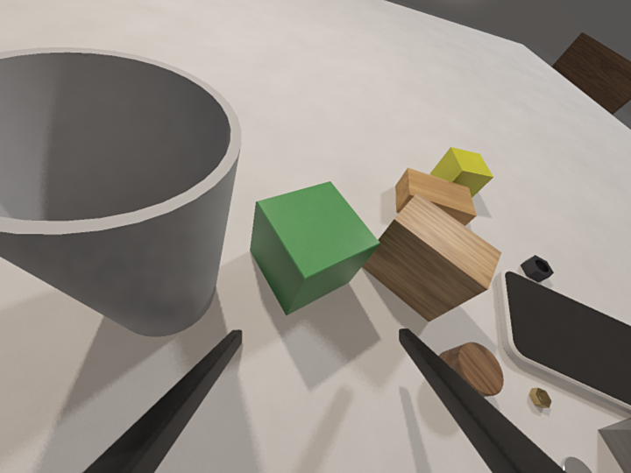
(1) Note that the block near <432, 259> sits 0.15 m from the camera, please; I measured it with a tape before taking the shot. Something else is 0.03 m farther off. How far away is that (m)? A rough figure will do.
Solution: 0.18 m.
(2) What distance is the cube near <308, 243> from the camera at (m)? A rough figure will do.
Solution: 0.13 m.
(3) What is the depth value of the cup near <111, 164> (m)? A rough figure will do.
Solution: 0.11 m.
